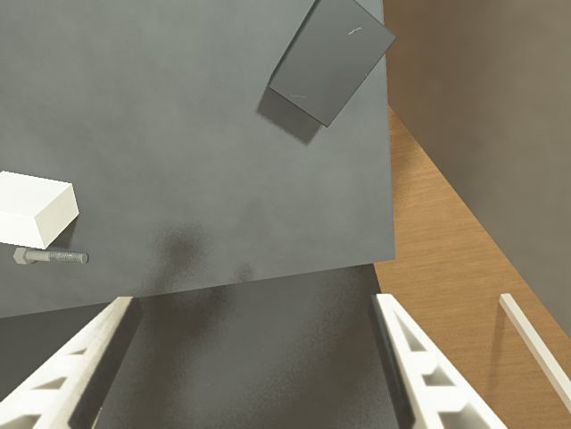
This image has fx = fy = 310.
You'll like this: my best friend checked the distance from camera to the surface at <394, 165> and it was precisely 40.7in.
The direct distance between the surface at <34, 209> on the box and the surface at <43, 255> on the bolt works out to 4.3in.
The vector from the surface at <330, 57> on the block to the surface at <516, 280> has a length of 61.1in.
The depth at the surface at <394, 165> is 40.7in.
